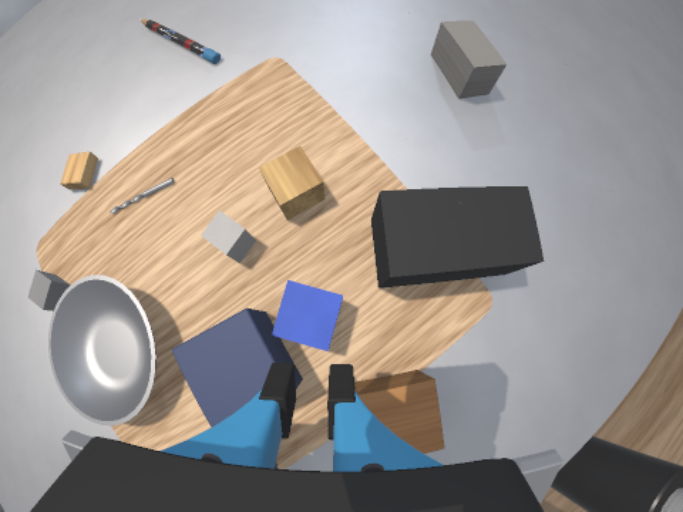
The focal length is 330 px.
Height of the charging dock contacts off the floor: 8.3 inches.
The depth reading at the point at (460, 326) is 7.8 inches.
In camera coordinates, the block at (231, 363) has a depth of 5.8 inches.
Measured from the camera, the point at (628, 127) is 9.4 inches away.
